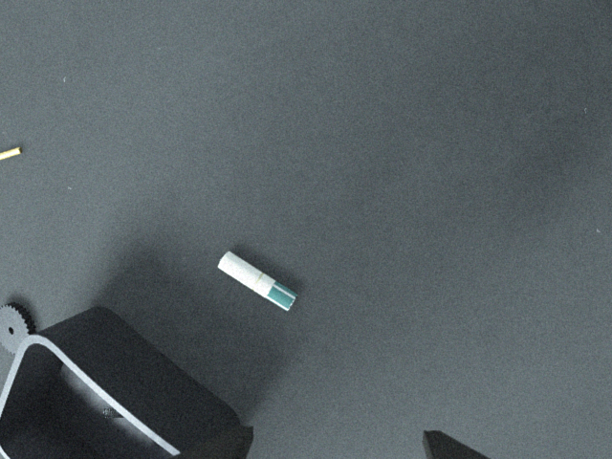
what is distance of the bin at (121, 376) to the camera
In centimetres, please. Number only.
19.6

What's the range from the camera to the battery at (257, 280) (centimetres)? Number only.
21.9

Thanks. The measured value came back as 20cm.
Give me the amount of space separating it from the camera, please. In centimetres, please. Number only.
20

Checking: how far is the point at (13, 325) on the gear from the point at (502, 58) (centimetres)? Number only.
32.6

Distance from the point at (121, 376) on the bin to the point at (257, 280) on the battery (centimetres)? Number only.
8.1

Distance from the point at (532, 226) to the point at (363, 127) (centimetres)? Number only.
9.9

